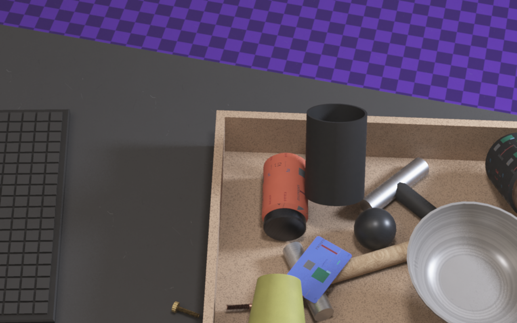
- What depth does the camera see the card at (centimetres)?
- 174 cm.
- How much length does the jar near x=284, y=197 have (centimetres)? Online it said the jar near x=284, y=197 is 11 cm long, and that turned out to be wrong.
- 12 cm.
